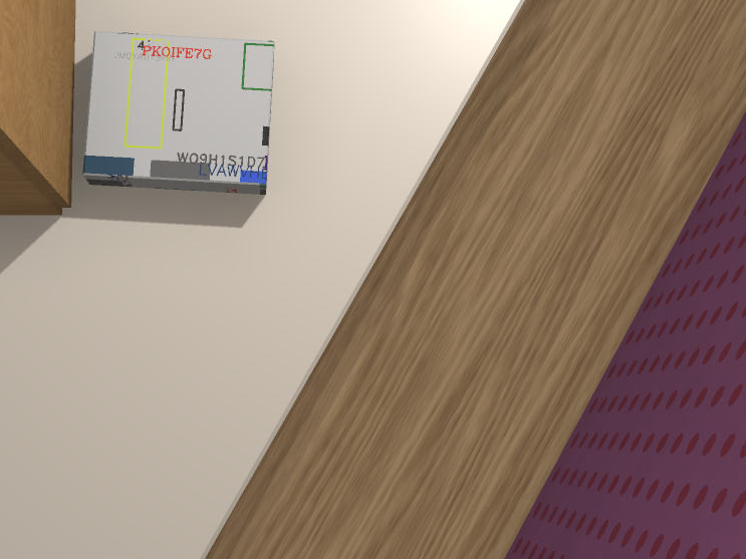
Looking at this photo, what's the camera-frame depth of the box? 64.2cm.
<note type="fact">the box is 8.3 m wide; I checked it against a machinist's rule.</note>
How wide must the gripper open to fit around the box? It looks closer to 8.3cm, so I'd double-check that 8.3 m.
